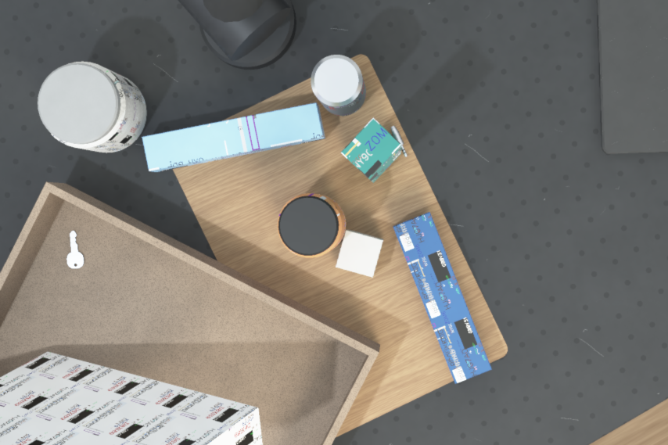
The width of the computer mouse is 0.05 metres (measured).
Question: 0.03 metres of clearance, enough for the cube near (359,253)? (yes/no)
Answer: No

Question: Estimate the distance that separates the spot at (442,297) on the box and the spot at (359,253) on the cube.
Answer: Approximately 0.1 metres

